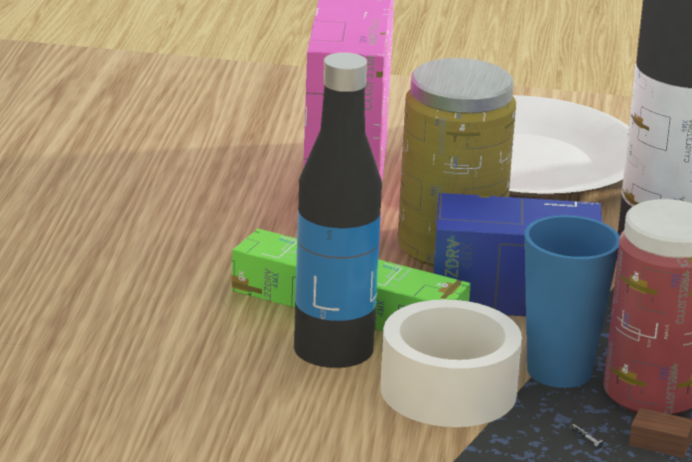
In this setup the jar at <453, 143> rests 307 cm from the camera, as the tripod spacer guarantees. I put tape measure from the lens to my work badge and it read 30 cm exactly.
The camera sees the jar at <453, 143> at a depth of 307 cm.
